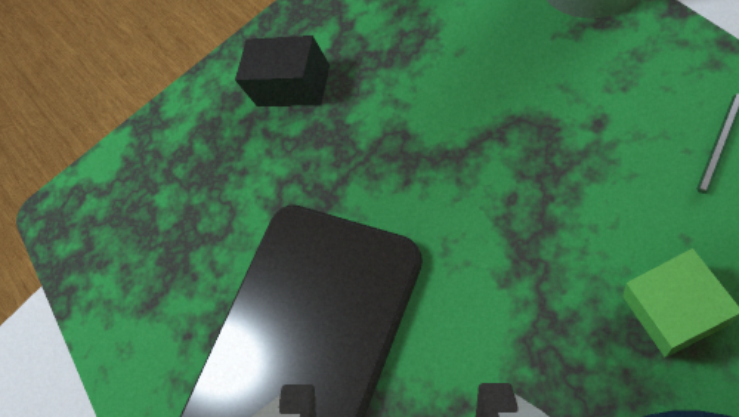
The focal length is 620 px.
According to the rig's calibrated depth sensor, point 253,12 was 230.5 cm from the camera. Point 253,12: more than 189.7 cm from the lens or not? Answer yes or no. Yes
